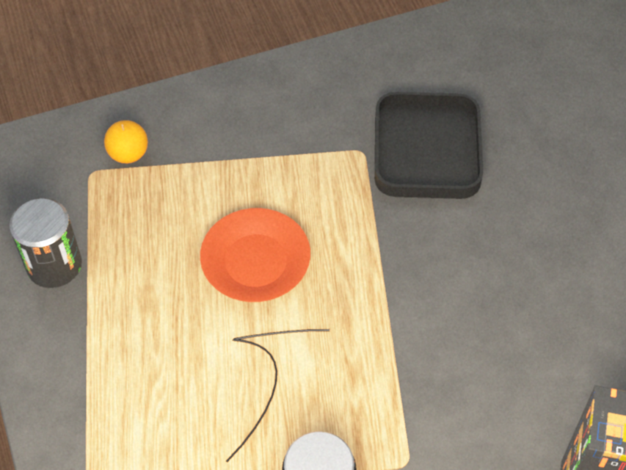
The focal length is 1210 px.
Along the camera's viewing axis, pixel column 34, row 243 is 1.5 m out.
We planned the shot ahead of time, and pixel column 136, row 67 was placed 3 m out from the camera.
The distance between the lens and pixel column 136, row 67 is 3 m.
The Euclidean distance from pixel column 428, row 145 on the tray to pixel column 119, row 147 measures 0.4 m.
